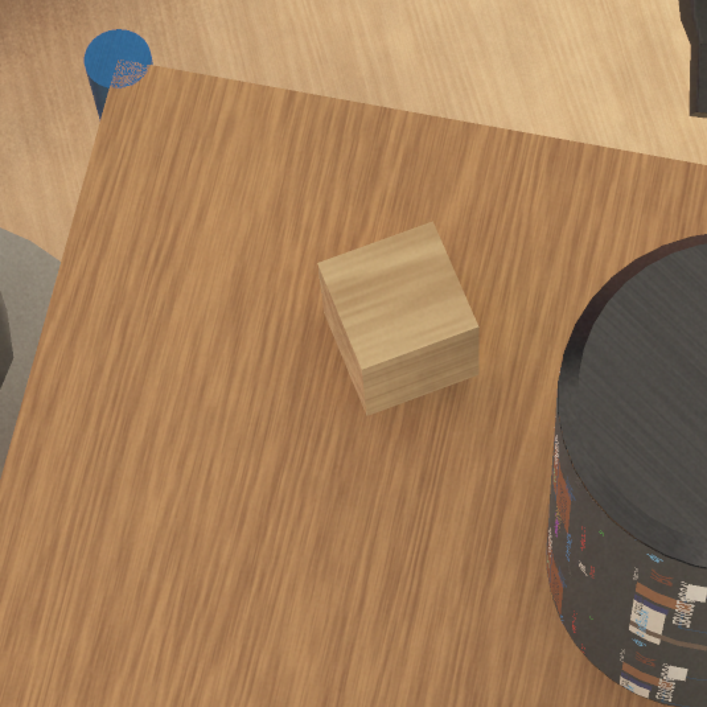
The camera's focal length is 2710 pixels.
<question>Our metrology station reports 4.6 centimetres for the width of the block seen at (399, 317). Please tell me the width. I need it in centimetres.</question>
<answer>4.6</answer>
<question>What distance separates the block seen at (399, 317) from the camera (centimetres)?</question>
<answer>85.2</answer>
